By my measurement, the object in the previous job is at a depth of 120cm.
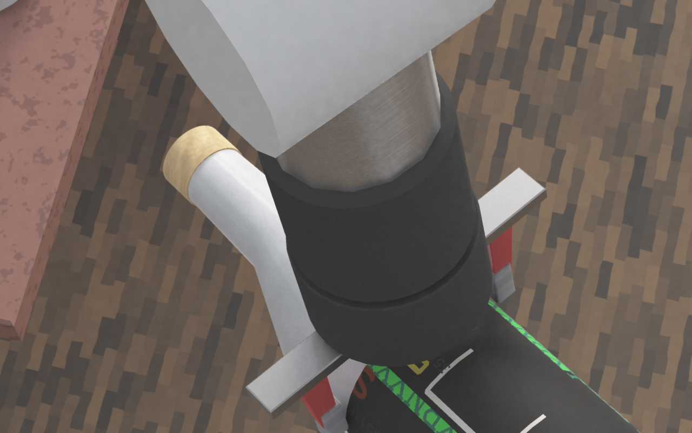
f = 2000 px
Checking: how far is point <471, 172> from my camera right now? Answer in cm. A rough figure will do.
Its depth is about 181cm.
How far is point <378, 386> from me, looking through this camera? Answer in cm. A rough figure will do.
Roughly 74cm from the viewpoint.
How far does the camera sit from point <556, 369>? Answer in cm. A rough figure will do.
It's roughly 74cm from the lens.
